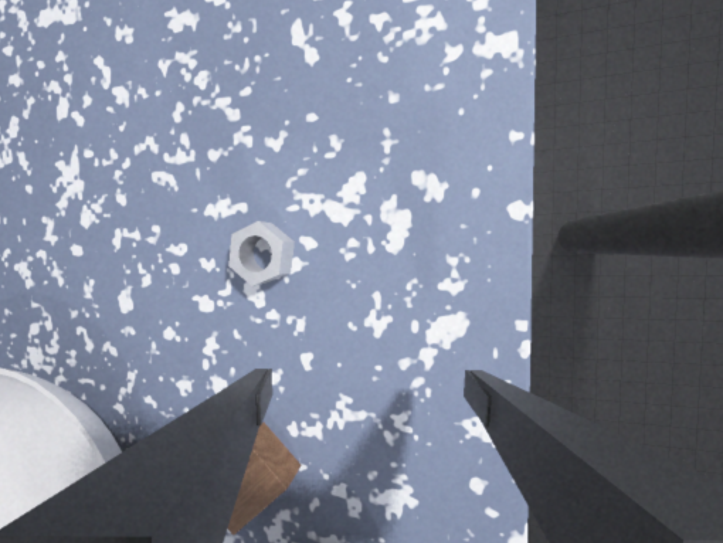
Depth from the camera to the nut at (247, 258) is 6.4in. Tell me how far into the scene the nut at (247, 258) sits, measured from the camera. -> 6.4in
